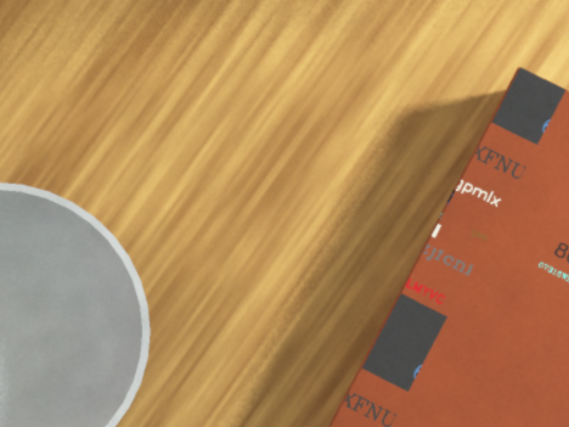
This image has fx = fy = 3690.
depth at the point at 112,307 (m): 1.46
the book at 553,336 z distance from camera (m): 1.45
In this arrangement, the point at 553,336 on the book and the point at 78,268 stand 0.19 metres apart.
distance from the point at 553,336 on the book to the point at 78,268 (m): 0.19
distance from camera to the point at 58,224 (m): 1.46
